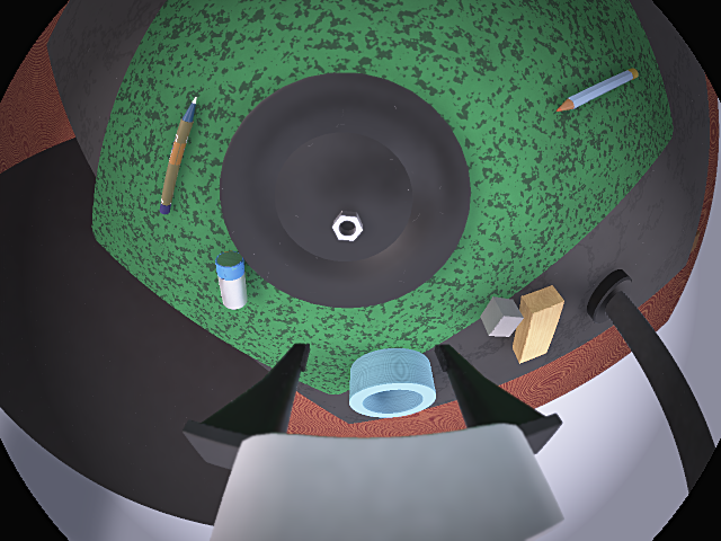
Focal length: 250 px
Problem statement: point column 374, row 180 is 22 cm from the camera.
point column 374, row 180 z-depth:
22 cm
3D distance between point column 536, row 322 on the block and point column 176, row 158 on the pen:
50.1 cm
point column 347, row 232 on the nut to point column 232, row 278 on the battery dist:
14.1 cm
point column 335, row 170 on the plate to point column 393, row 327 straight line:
22.7 cm
